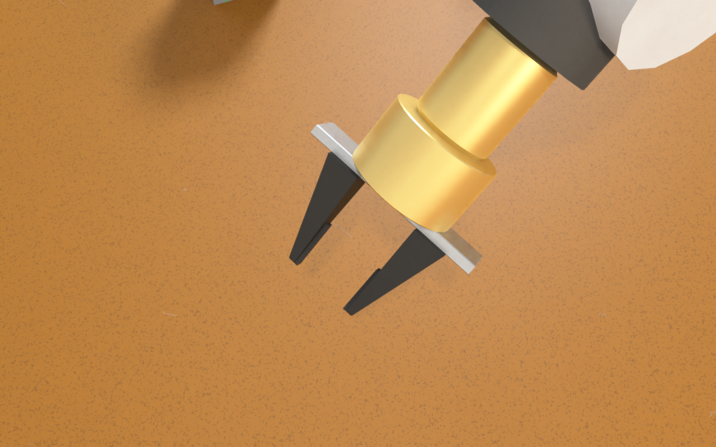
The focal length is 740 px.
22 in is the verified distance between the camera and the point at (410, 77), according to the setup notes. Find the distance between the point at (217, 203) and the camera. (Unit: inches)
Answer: 20 in.
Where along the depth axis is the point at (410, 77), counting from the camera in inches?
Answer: That's 22 in.
